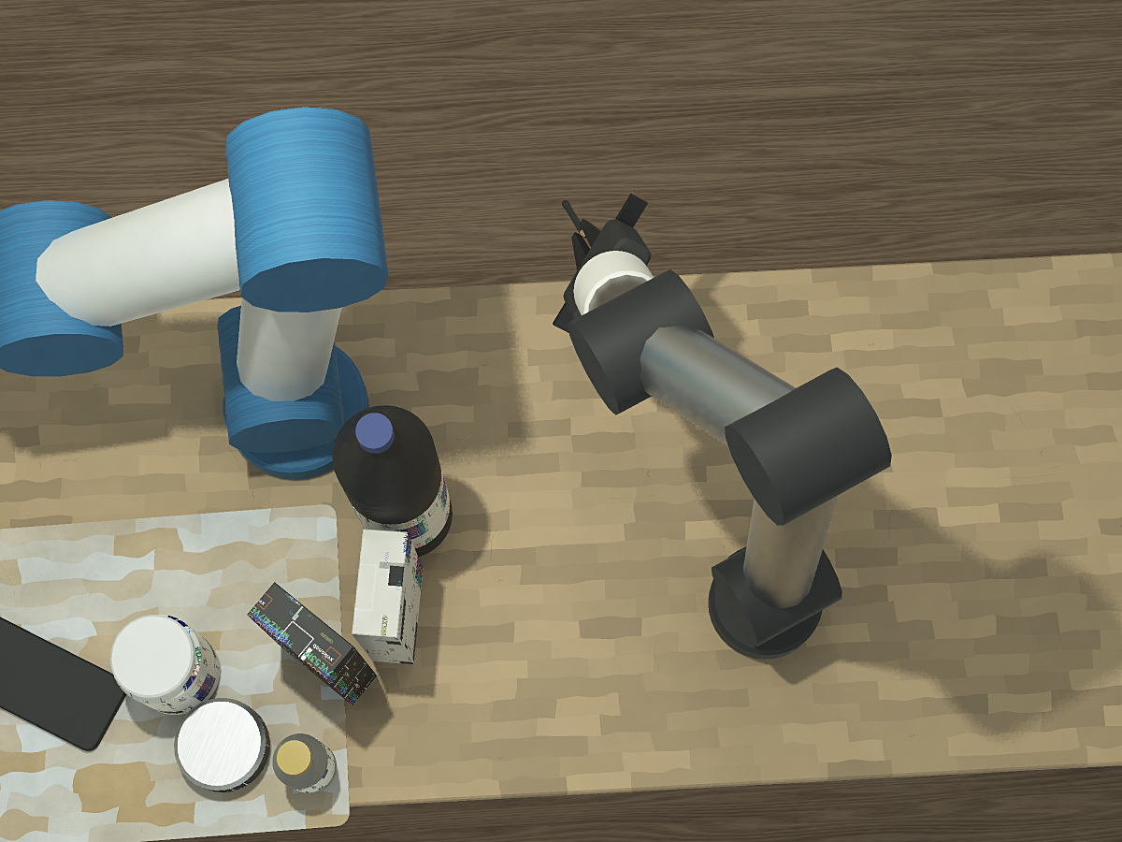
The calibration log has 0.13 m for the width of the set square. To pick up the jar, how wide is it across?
0.08 m

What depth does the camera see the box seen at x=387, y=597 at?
1.55 m

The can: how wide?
0.08 m

